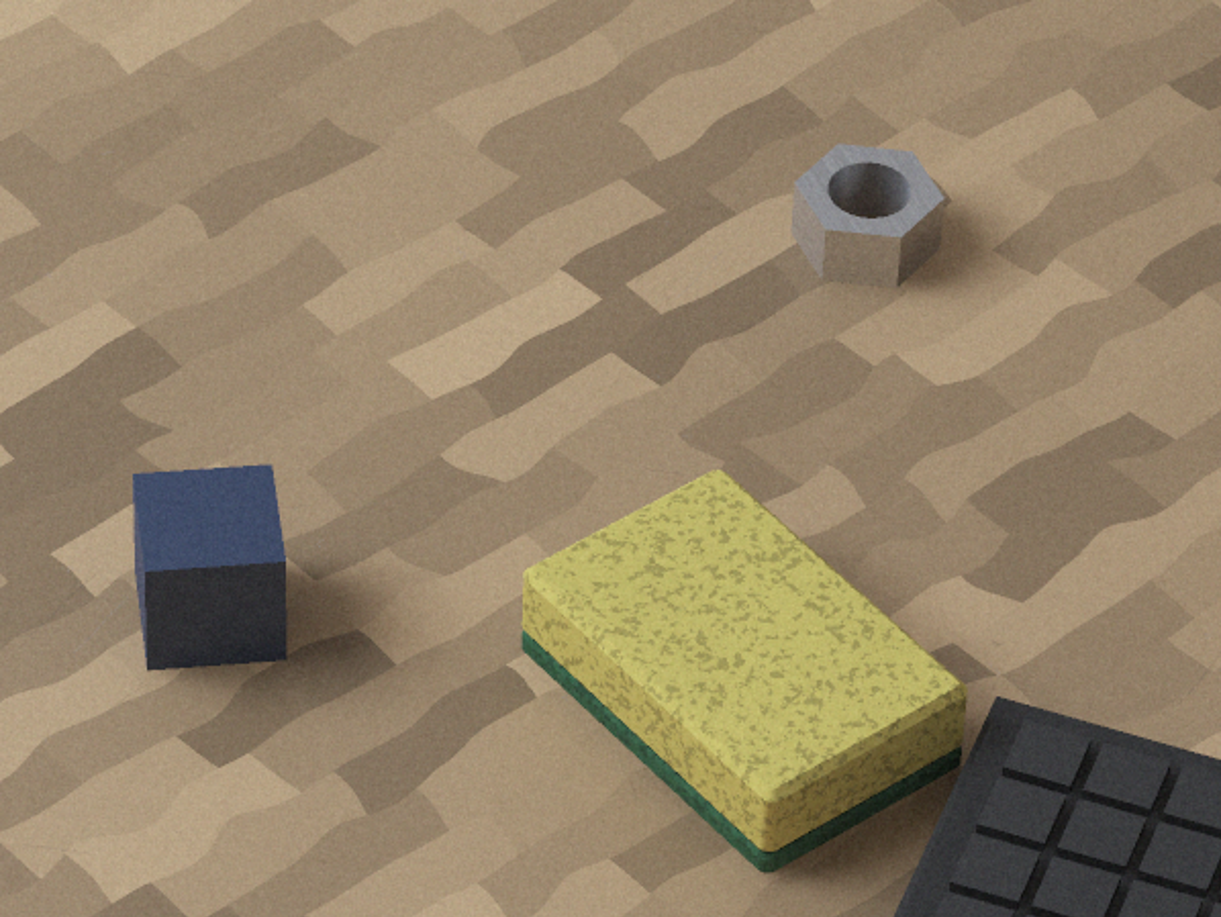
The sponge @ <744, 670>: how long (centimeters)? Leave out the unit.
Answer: 9
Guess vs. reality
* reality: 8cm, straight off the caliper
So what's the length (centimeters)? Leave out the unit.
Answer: 8
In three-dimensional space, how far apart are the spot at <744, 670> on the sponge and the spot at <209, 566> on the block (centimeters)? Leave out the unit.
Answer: 11
